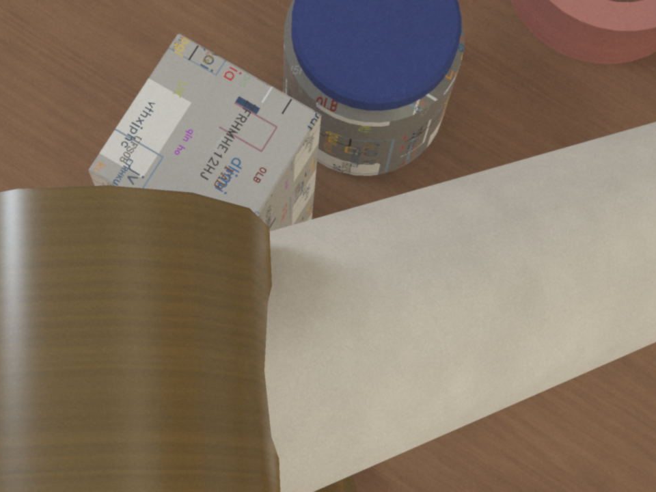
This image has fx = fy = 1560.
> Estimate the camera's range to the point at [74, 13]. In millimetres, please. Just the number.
838
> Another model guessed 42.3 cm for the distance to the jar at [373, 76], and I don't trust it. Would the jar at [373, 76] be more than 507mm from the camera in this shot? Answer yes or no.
yes
